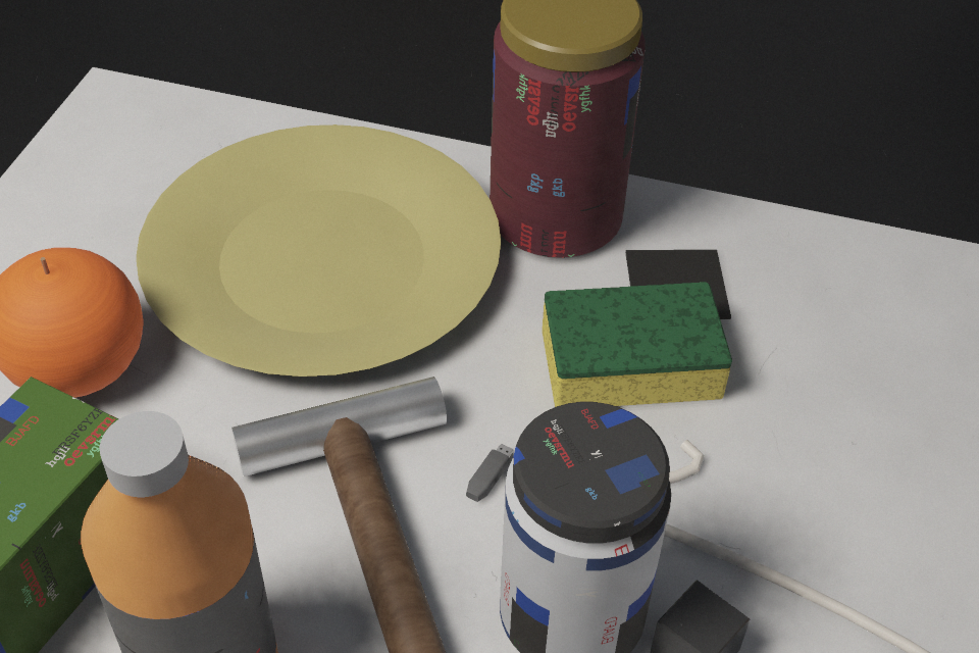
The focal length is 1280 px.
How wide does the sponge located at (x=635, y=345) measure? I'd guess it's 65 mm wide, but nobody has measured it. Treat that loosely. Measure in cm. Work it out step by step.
Distance from the camera ~ 71.2 cm
Edges: (633, 286), (640, 404)
Apparent size = sqrt((640 - 633)**2 + (404 - 286)**2) = 118 px
Physical size = distance from the camera * apparent size / focal length = 71.2 * 118 / 1280 = 6.6 cm
